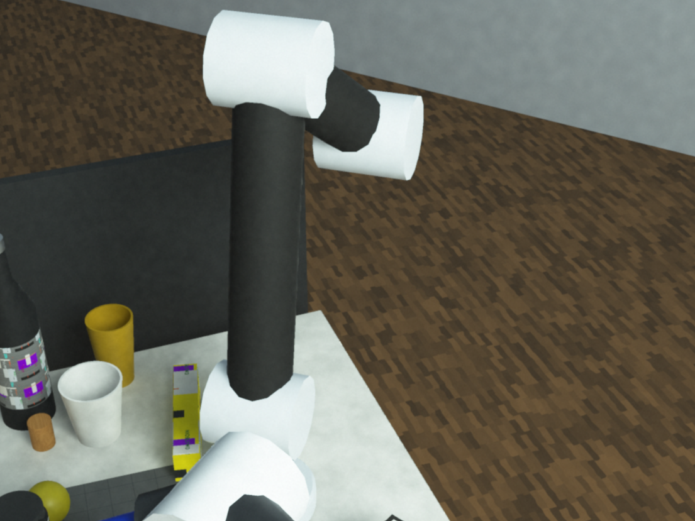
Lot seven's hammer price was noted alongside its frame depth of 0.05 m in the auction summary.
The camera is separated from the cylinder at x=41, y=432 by 1.44 m.
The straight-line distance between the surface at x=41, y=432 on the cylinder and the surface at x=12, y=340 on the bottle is 0.14 m.
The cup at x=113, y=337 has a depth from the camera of 1.5 m.
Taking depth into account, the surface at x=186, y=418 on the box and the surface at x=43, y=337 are 0.38 m apart.
